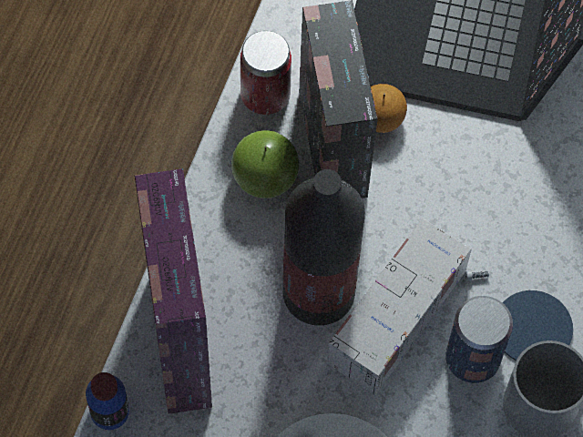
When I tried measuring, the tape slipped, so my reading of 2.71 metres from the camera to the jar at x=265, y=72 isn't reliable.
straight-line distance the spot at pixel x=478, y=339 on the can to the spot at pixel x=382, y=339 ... 0.12 metres
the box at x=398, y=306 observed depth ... 2.21 metres
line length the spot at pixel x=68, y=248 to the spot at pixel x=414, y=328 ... 1.03 metres
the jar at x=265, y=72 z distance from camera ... 2.29 metres
